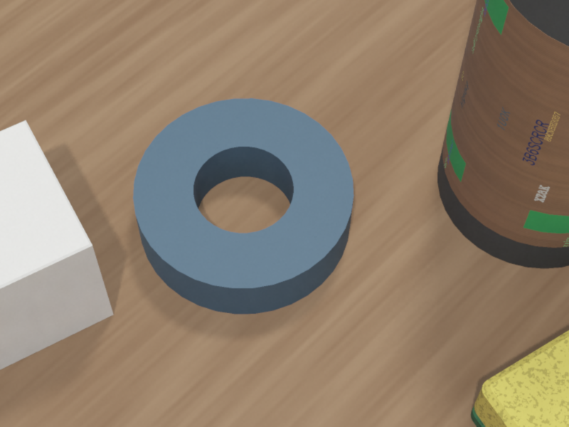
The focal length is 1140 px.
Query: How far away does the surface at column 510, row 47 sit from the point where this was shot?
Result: approximately 0.291 metres
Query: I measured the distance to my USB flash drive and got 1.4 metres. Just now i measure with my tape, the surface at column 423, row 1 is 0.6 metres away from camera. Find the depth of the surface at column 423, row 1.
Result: 0.6 metres
